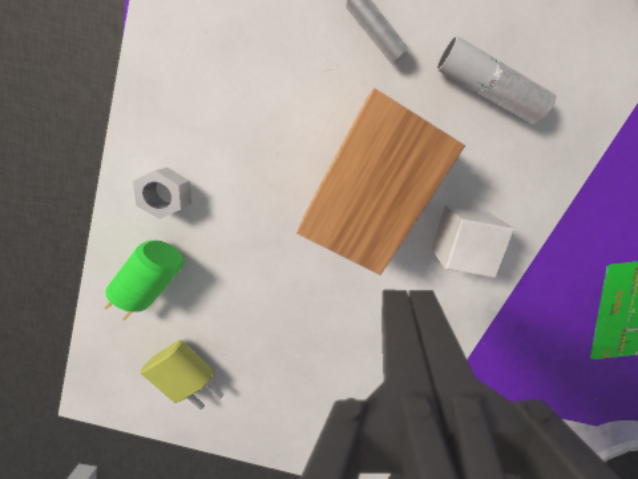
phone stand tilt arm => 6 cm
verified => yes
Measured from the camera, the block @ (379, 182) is 15 cm away.
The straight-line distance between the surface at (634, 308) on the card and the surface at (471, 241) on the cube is 17 cm.
